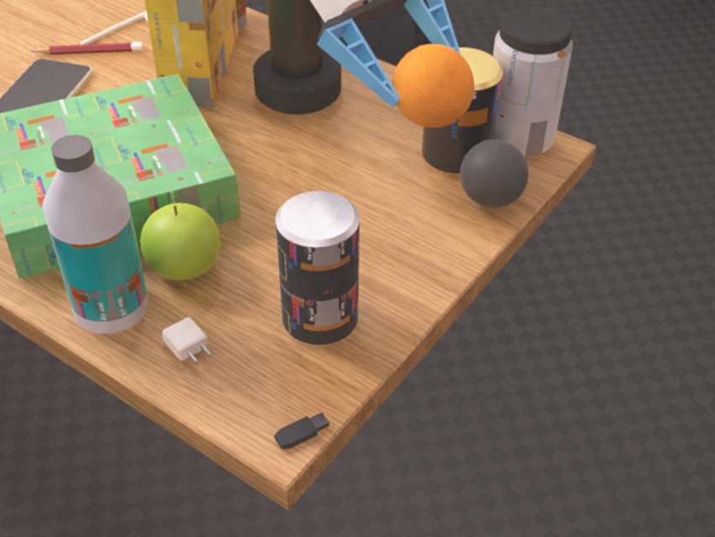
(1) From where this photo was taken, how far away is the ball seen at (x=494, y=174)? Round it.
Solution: 0.89 meters
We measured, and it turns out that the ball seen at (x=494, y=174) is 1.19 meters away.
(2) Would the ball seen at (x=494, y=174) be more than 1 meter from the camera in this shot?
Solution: yep
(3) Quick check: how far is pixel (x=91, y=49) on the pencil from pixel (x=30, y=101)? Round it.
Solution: 0.16 meters
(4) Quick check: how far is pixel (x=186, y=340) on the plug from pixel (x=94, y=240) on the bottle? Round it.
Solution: 0.15 meters
